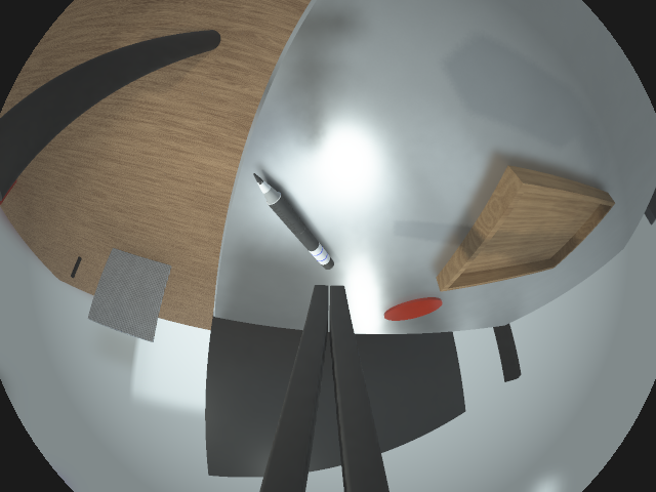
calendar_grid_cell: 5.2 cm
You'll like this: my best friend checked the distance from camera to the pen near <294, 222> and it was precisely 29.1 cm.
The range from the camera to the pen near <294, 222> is 29.1 cm.
